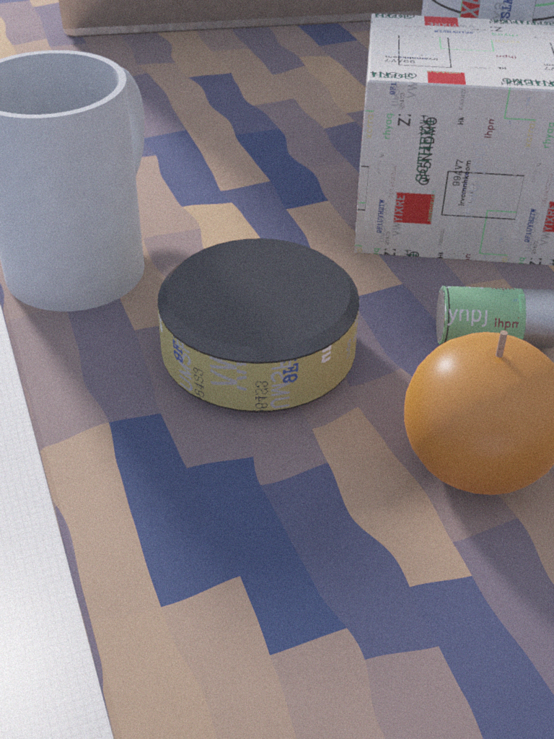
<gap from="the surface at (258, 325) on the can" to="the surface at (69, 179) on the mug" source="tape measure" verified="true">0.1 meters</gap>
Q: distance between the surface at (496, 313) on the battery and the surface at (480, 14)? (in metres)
Straight line: 0.18 meters.

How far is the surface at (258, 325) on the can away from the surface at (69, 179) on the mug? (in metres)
That's given as 0.1 meters.

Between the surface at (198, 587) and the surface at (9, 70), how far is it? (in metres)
It comes to 0.24 meters.

